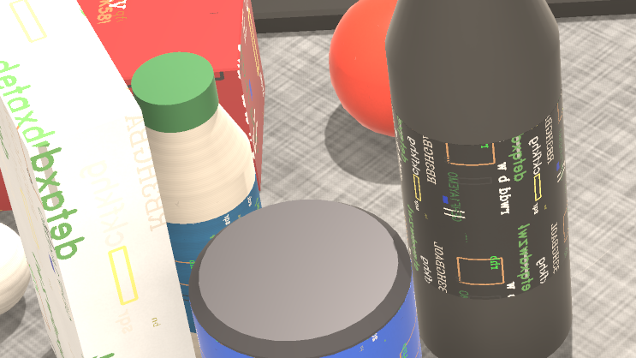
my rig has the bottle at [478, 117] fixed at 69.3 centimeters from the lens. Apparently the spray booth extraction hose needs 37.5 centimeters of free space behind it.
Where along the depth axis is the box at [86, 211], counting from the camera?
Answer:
approximately 66.1 centimeters
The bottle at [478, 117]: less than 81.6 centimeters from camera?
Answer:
yes
